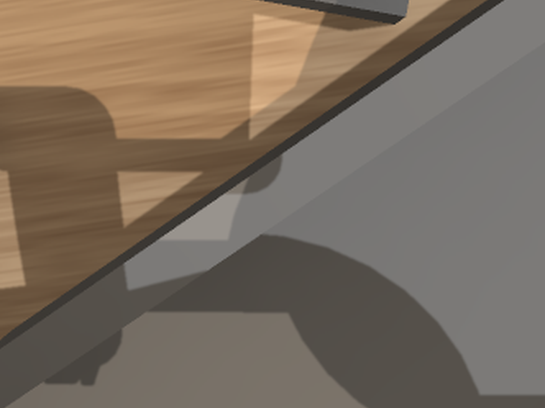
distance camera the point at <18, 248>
131 mm
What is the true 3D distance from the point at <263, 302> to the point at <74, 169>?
35 mm
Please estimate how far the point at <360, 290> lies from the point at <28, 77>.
58 mm
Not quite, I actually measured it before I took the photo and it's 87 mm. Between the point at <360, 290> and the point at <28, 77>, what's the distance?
87 mm
